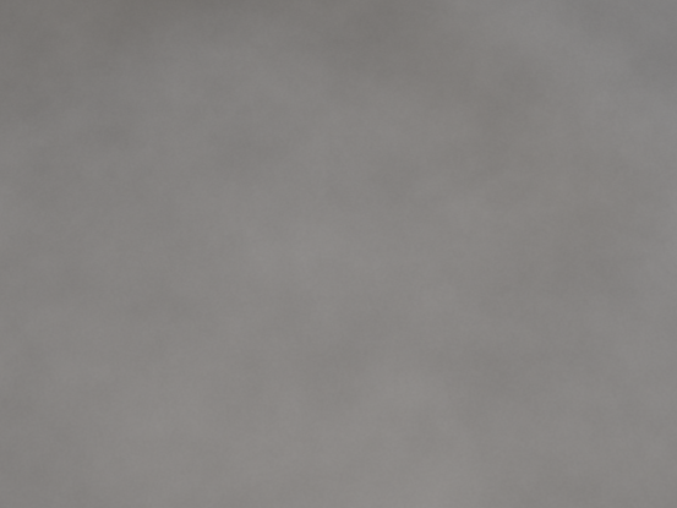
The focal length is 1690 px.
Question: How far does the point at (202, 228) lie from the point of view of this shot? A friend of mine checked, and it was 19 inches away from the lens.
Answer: 19 inches

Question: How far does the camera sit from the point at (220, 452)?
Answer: about 17.5 inches

